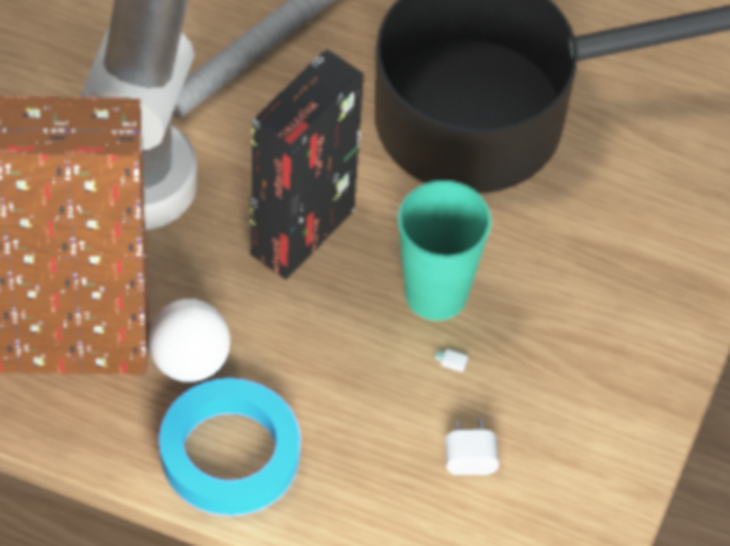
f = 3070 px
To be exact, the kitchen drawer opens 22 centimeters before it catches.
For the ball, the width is 6 centimeters.
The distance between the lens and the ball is 247 centimeters.
